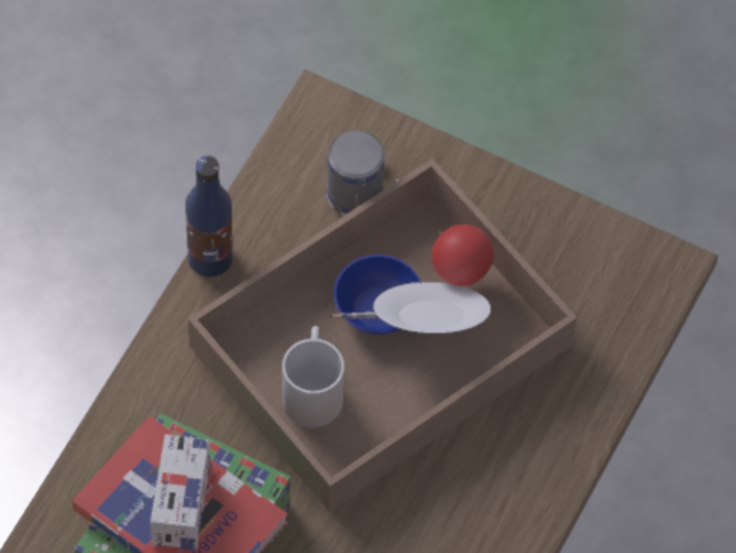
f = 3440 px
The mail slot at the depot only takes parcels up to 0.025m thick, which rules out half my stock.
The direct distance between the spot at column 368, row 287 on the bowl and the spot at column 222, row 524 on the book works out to 0.4m.
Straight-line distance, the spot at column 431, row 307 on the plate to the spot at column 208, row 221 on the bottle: 0.3m.
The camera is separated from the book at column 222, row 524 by 4.2m.
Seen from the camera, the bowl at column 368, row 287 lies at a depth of 4.5m.
